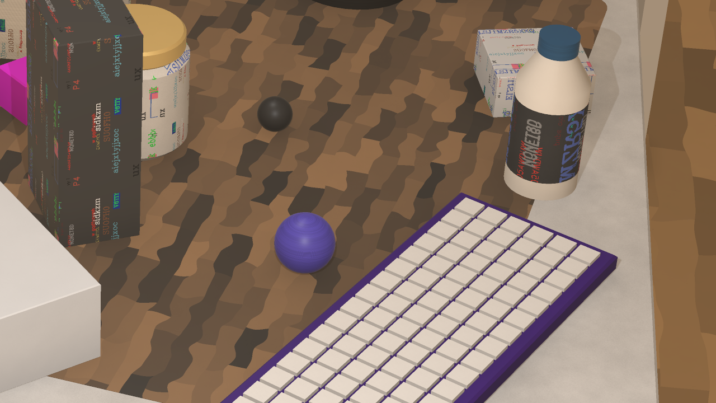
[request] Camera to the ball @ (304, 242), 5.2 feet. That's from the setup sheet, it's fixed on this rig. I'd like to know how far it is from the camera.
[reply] 5.2 feet.
